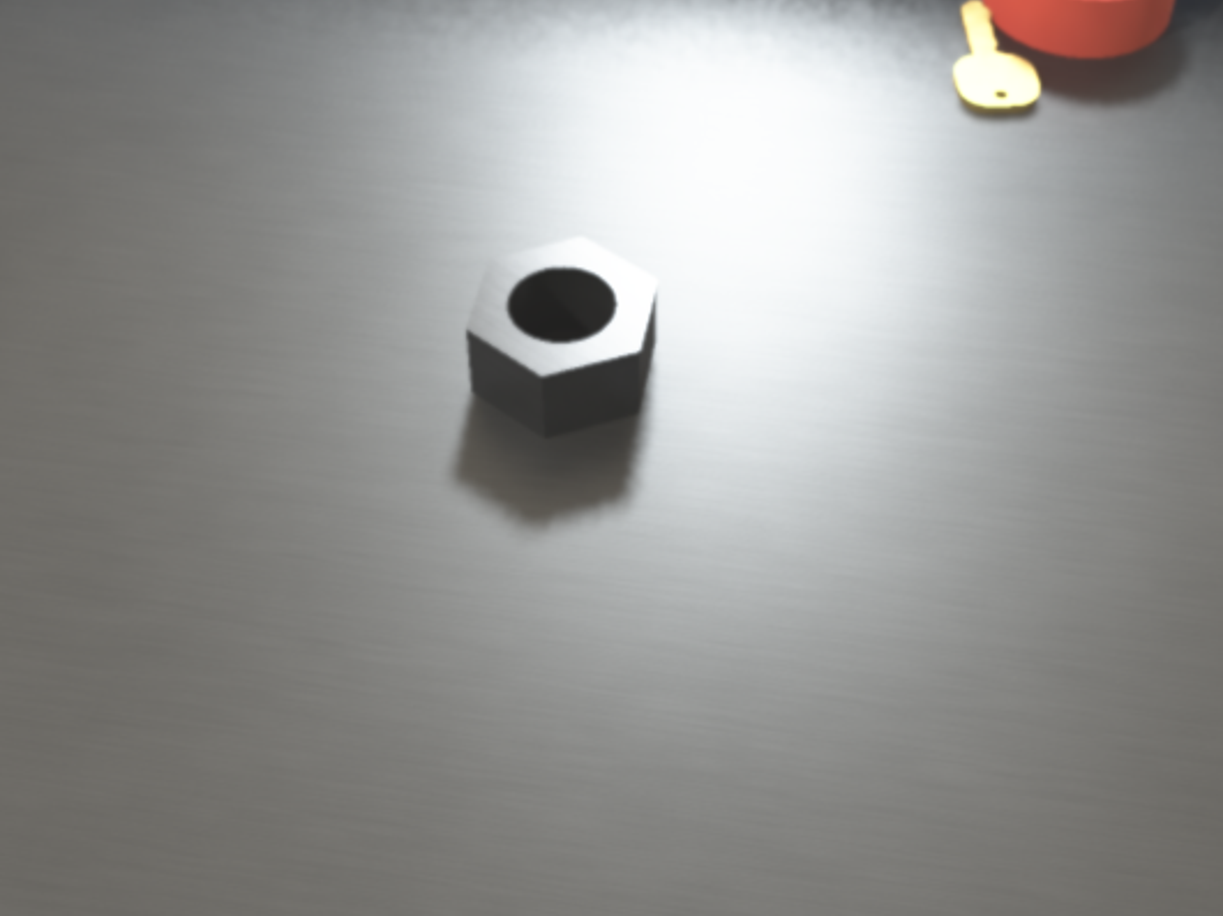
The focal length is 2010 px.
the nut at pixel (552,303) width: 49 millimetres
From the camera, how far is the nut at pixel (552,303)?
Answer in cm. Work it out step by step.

Physical span ≈ 4.9 cm (given)
Endpoints: (467, 338), (654, 338)
Span in the image = 654 - 467 = 187 px
Depth = focal length × physical span / span in the image = 2010 × 4.9 / 187 = 52.7 cm
